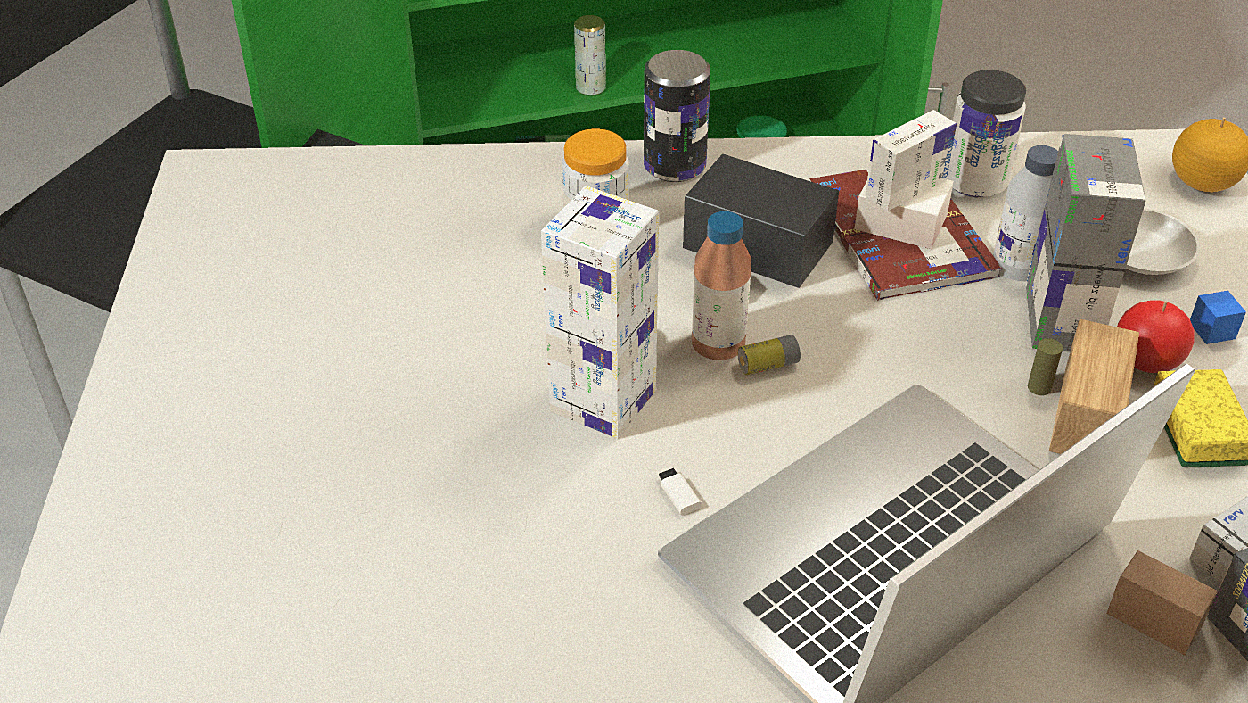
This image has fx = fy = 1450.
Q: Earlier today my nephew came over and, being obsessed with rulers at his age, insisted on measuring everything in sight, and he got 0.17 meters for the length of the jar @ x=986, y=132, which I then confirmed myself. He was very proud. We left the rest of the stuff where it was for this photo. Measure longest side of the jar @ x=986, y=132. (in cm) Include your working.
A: Actual size = 17.0 cm, as given
Answer: 17.0 cm
